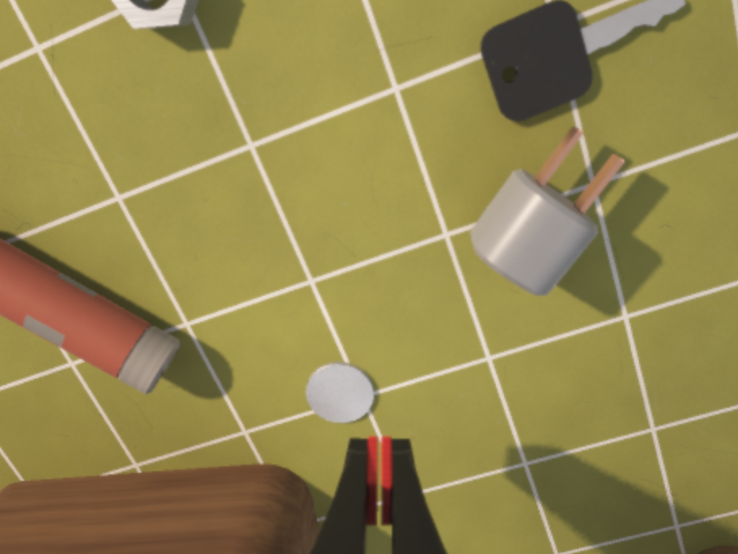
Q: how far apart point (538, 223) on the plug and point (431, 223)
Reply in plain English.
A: I'd say 0.038 m.
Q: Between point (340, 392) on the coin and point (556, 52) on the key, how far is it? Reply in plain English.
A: Around 0.114 m.
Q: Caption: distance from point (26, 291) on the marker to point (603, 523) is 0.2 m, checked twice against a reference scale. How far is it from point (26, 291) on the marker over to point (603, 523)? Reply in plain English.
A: From what you told me, 0.2 m.
